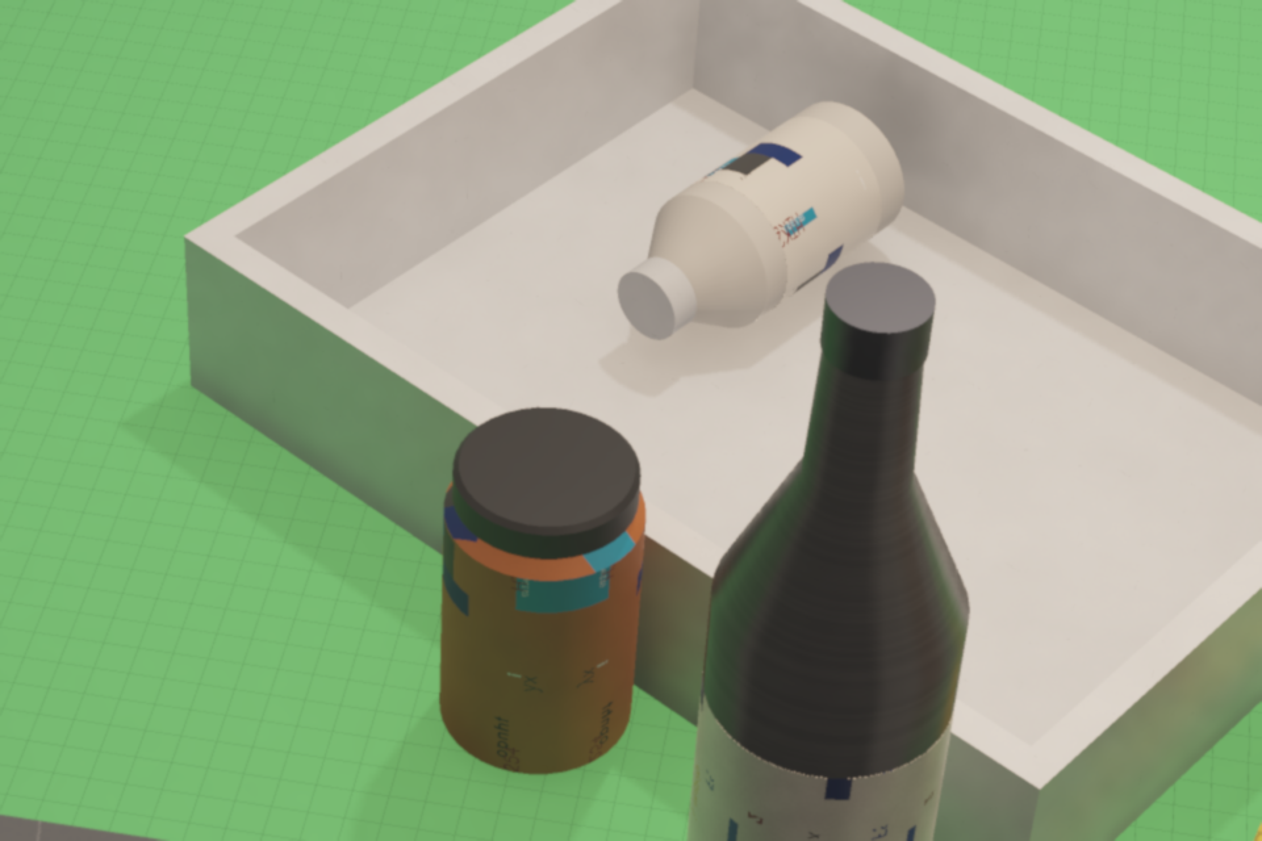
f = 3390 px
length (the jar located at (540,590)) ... 13 cm
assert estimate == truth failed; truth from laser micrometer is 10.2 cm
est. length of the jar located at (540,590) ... 10.2 cm
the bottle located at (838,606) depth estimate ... 75.1 cm
